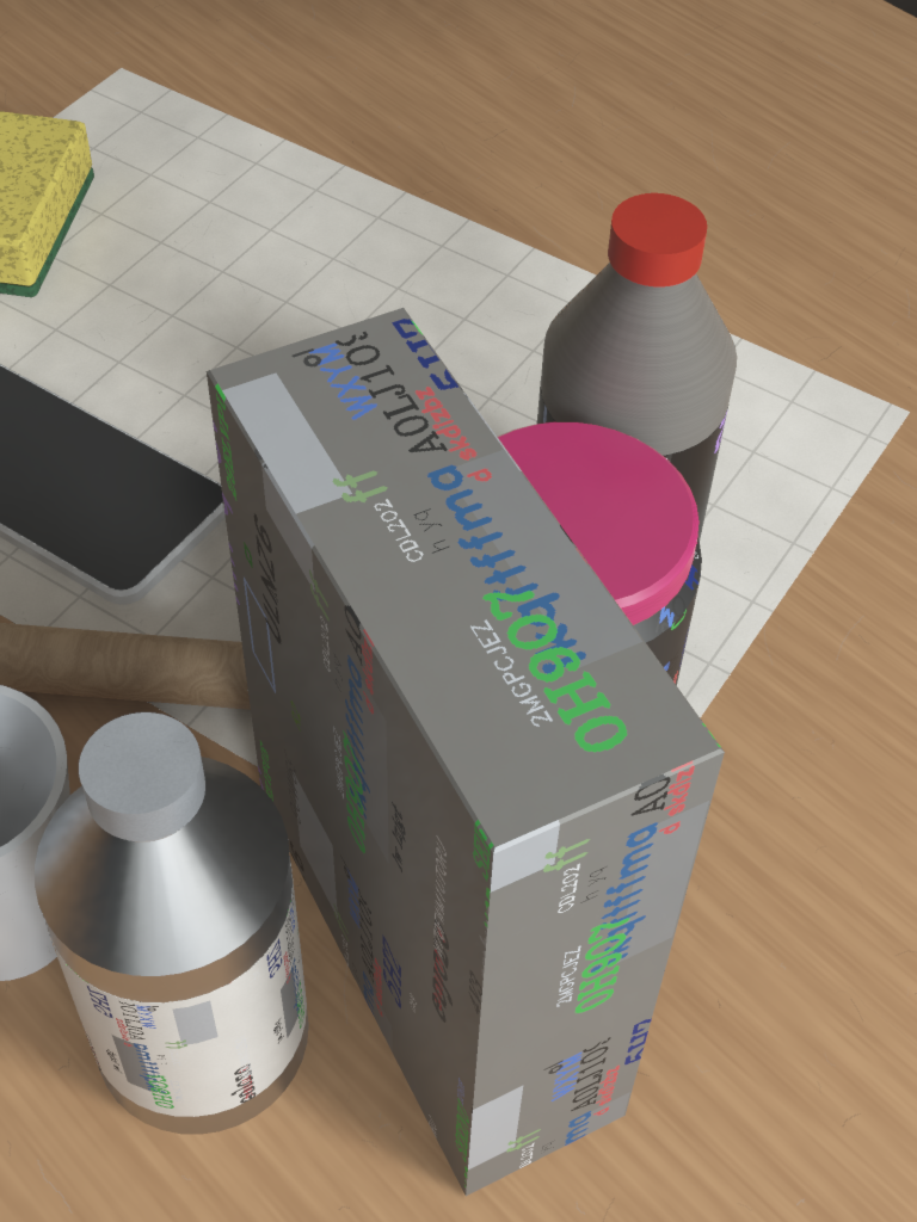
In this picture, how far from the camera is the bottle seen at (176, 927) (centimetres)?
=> About 42.5 cm
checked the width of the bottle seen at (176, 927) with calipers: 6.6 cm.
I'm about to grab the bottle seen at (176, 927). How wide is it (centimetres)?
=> 6.6 cm
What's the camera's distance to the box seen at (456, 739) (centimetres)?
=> About 35.6 cm
